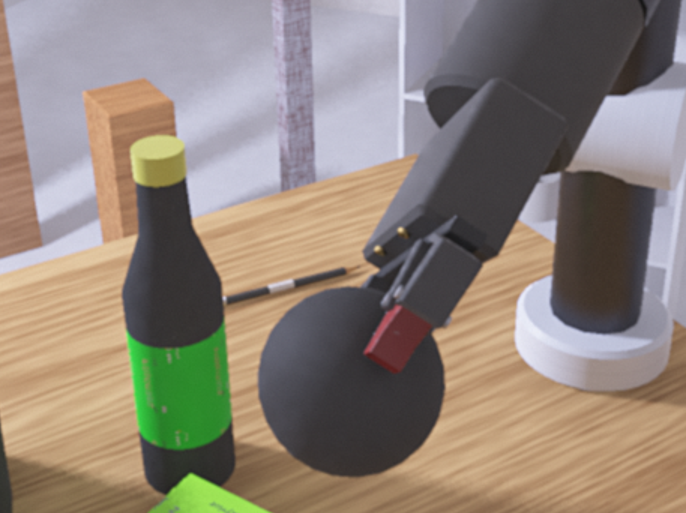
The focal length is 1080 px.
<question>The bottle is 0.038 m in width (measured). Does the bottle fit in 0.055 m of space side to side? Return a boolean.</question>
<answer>True</answer>
